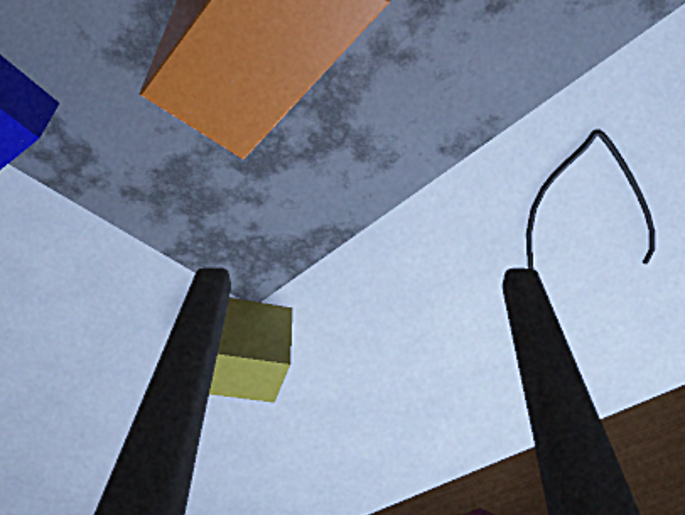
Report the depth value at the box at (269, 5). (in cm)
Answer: approximately 18.9 centimeters
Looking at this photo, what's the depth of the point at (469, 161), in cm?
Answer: approximately 34.6 centimeters
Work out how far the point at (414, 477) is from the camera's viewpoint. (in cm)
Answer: approximately 63.3 centimeters
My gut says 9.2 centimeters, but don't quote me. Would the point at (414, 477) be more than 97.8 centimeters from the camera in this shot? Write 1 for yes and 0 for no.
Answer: 0
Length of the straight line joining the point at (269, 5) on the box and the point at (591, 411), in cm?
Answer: approximately 15.1 centimeters
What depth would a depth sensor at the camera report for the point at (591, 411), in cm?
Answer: approximately 10.3 centimeters
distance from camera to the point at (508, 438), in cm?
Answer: approximately 58.2 centimeters
